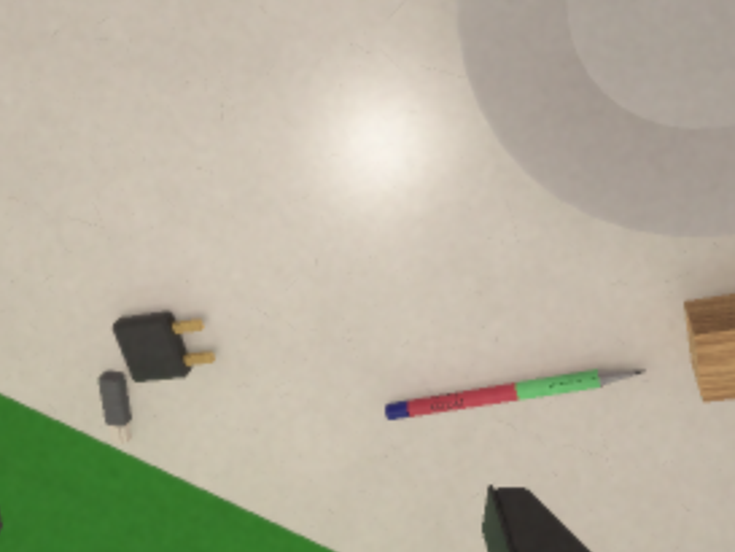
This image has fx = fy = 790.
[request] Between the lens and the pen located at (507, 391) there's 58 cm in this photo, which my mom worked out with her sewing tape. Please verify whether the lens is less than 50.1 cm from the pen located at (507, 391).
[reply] No.
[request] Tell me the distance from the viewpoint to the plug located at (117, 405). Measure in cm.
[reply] 65.3 cm.
